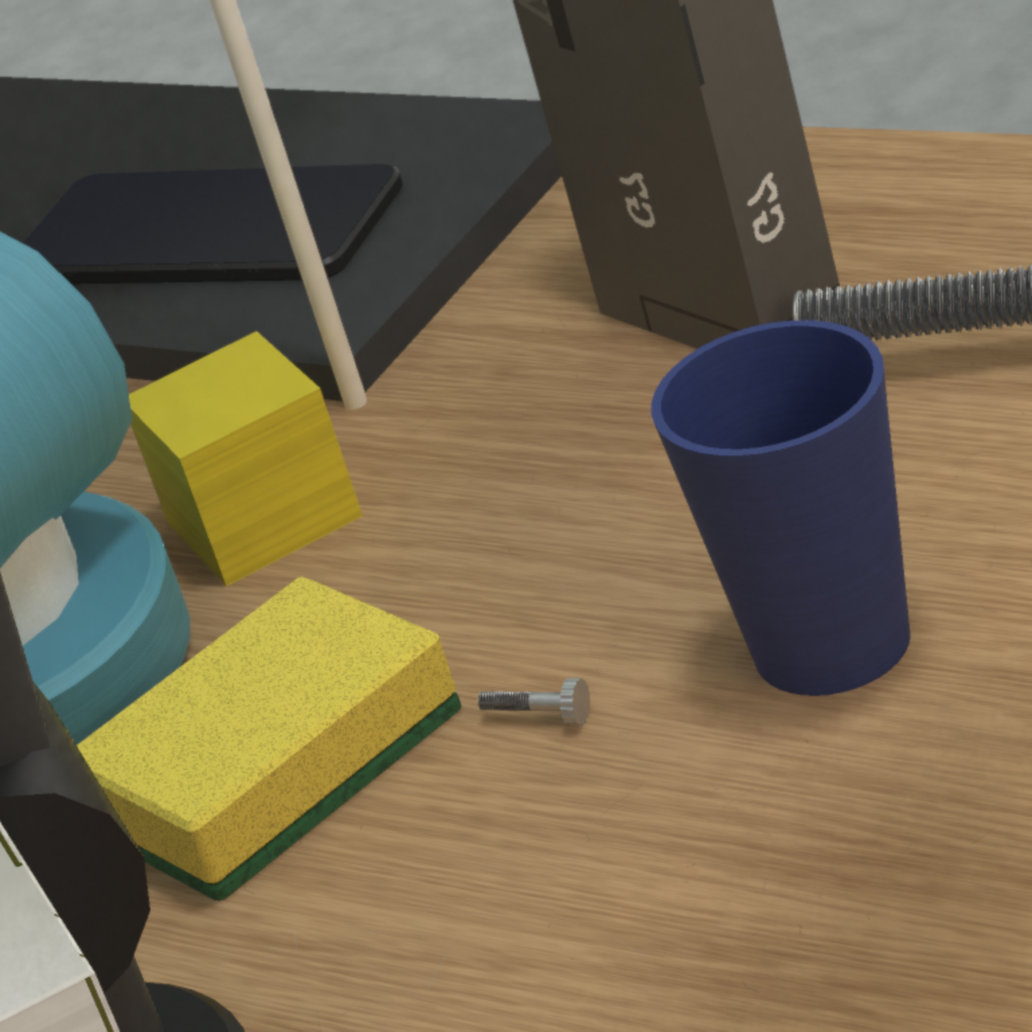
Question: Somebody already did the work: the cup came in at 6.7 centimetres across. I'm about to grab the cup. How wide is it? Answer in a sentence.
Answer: The answer is 6.7 centimetres.

